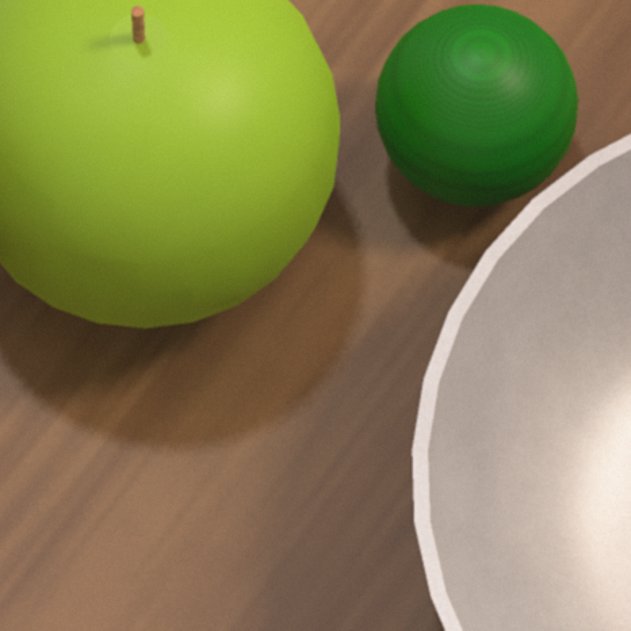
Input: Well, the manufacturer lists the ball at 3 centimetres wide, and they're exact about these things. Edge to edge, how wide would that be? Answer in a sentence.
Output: No need to estimate: it's 3 centimetres.
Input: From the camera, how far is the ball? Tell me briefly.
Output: 55.2 centimetres.
